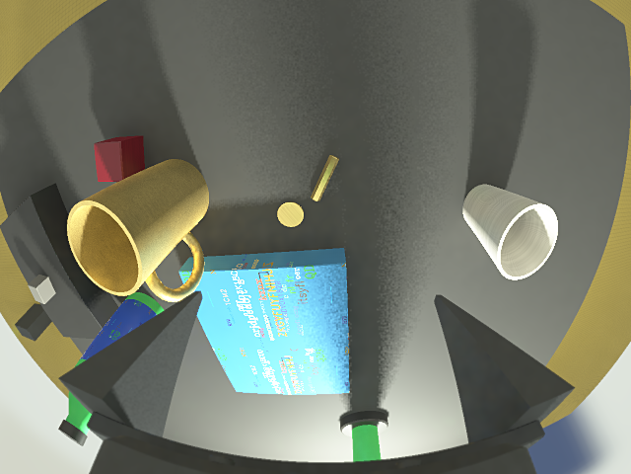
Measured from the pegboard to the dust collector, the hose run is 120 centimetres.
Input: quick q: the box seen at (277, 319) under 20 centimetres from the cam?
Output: no
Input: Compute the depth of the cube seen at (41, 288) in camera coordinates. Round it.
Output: 22 centimetres
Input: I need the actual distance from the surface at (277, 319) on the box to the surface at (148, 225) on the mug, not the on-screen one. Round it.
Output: 16 centimetres
